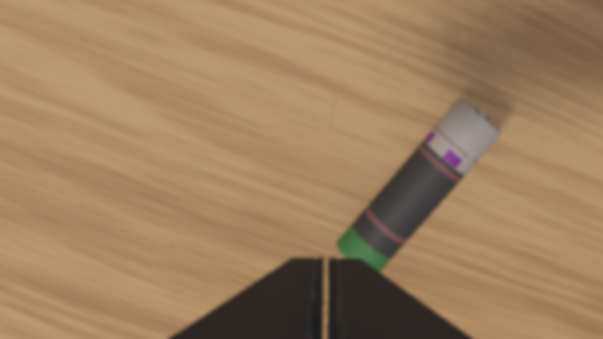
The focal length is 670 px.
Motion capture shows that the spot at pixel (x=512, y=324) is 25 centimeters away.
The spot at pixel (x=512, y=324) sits 25 centimeters from the camera.
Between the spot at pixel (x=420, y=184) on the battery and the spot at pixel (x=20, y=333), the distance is 17 centimeters.
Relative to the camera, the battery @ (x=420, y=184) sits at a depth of 21 centimeters.
